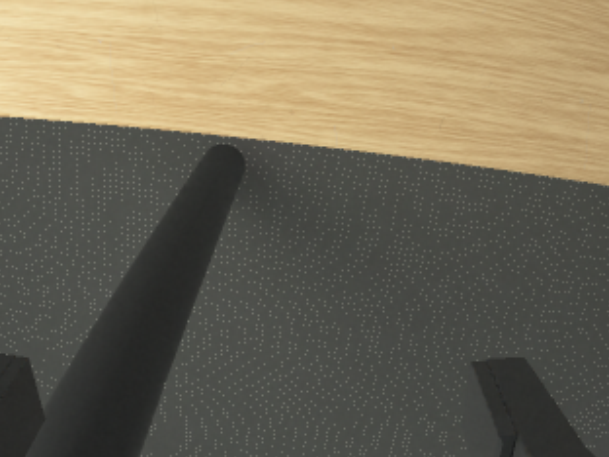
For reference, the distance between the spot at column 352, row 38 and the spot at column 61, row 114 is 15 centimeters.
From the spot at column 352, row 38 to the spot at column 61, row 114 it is 15 centimeters.
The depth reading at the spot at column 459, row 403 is 151 centimeters.
